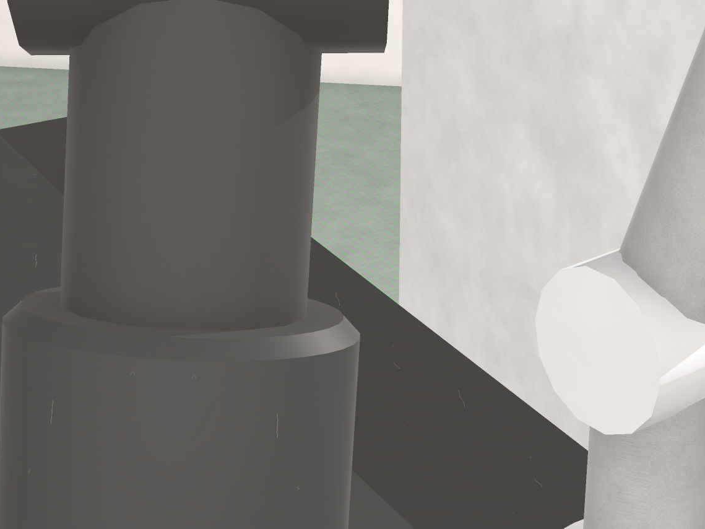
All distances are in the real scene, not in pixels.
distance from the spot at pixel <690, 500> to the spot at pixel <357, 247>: 2.159 m
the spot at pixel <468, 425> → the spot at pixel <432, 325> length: 0.739 m
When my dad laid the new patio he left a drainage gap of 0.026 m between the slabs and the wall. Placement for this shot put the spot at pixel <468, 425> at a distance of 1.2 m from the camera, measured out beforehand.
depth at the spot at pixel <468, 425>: 1.2 m
